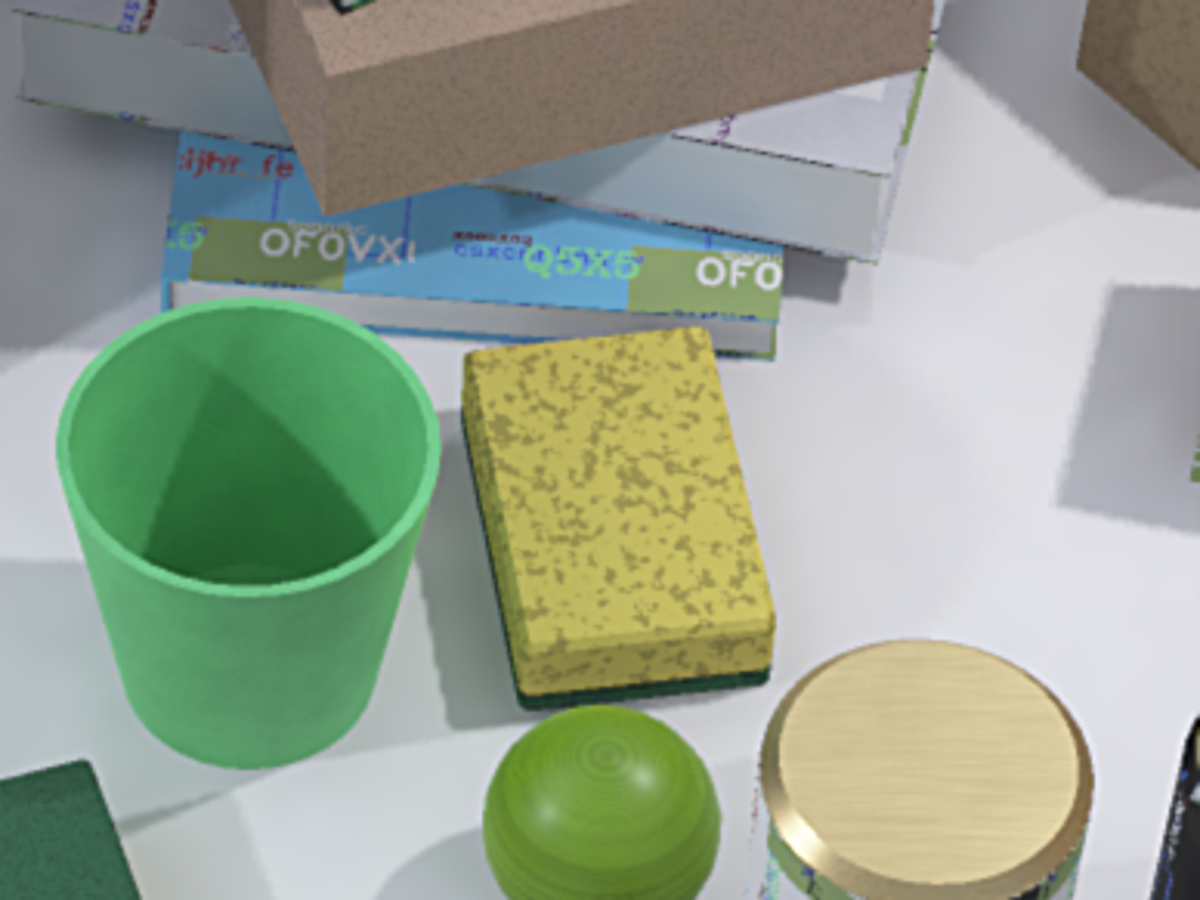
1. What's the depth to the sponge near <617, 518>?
Approx. 4.5 ft
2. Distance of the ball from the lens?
Approx. 4.3 ft
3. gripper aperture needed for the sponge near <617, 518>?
Approx. 0.2 ft
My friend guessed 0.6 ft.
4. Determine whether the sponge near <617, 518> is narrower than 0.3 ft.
Yes
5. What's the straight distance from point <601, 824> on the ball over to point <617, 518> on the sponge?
Approx. 0.4 ft
